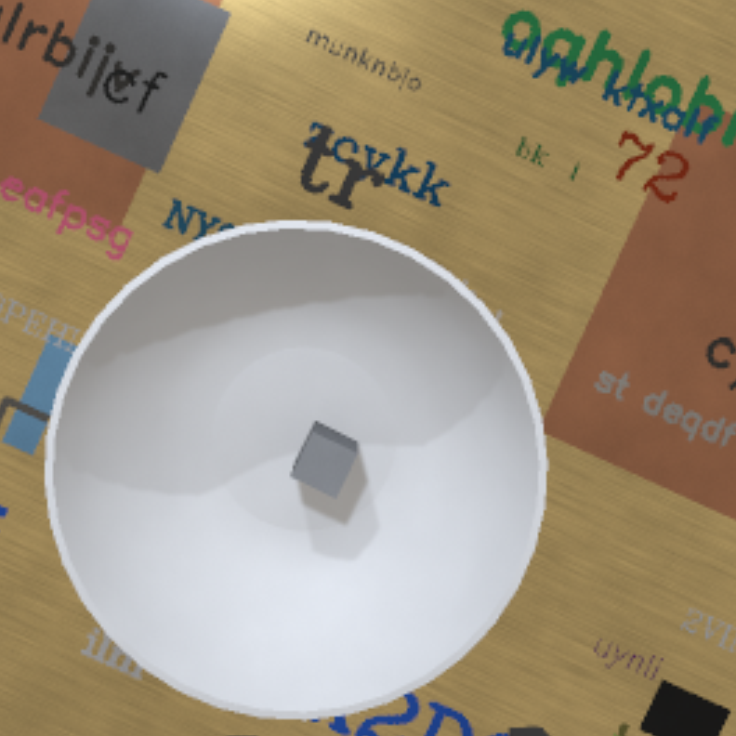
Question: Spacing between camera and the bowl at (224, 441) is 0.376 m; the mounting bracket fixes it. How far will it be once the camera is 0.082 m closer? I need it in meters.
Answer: 0.294 m.

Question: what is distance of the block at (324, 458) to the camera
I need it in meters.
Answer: About 0.357 m.

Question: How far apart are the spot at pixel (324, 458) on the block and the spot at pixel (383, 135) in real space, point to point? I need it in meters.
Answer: About 0.132 m.

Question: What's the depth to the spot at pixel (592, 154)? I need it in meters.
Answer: About 0.362 m.

